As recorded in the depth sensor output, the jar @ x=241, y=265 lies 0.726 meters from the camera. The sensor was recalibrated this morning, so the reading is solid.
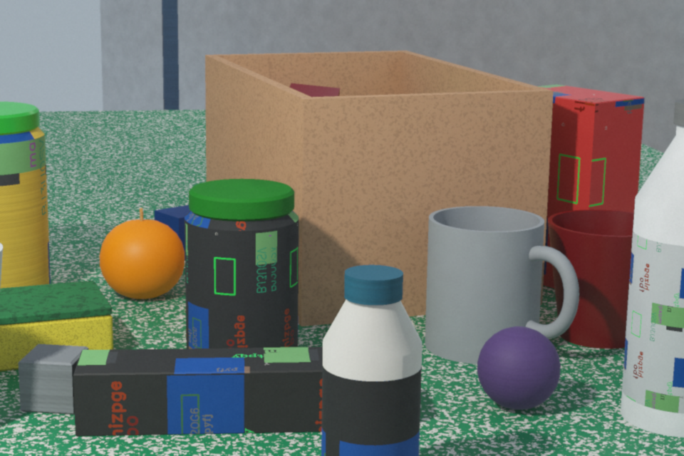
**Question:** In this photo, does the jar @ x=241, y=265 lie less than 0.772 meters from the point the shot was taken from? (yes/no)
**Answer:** Yes

